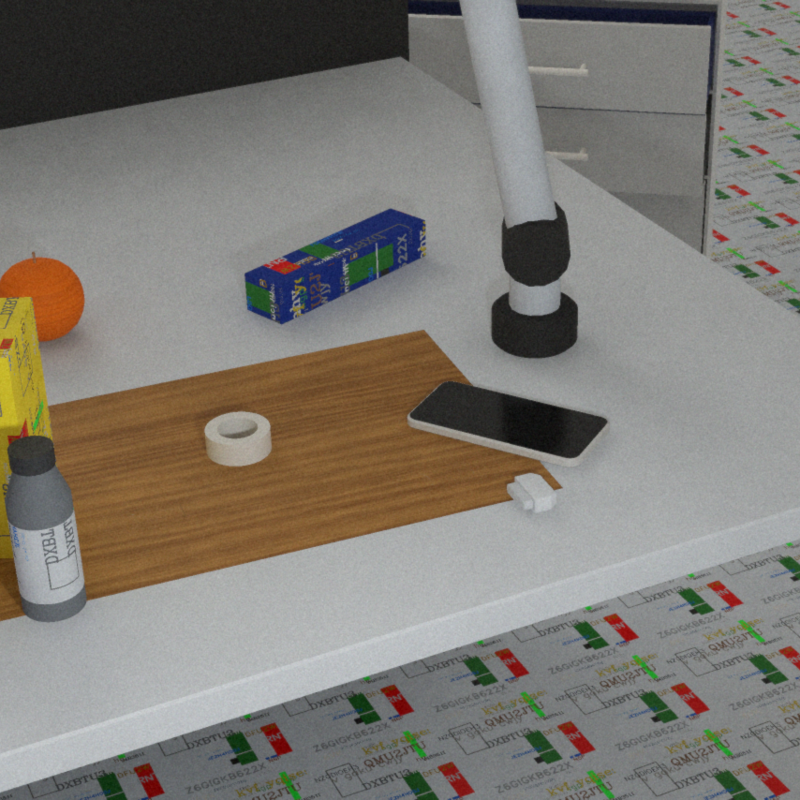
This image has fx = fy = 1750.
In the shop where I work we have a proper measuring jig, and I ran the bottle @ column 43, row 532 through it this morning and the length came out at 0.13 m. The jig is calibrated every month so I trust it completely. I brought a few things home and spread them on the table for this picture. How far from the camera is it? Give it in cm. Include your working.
Real size = 13.0 cm (given)
Endpoints: (28, 436), (57, 620)
Size in pixels = √((57 − 28)² + (620 − 436)²) = 186 px
Distance from the camera = focal length × real size ÷ size in pixels = 1750 × 13.0 ÷ 186 = 122.3 cm
